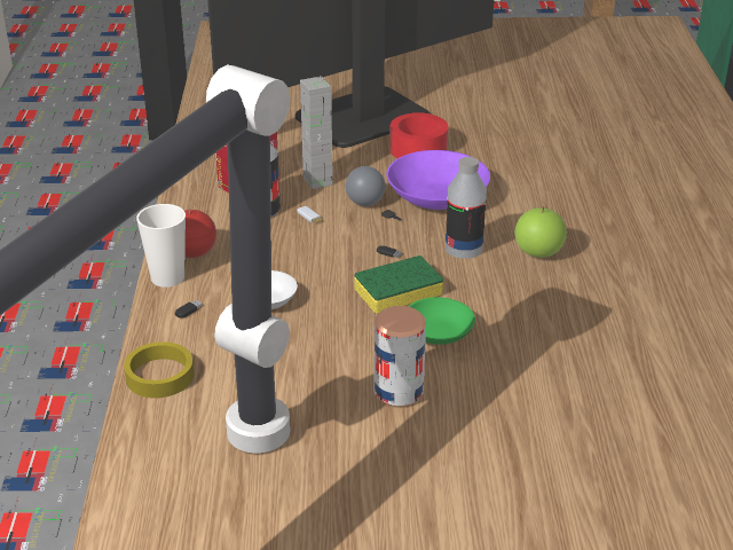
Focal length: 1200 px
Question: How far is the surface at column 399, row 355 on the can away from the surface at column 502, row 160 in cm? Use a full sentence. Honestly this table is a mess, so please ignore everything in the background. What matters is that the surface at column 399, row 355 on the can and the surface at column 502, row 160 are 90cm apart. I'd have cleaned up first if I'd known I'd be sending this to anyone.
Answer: As the crow flies, the surface at column 399, row 355 on the can to the surface at column 502, row 160 is 90cm.

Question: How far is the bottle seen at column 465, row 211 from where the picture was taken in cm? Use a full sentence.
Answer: The camera sees the bottle seen at column 465, row 211 at a depth of 231cm.

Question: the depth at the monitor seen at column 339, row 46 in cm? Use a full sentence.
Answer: Seen from the camera, the monitor seen at column 339, row 46 lies at a depth of 274cm.

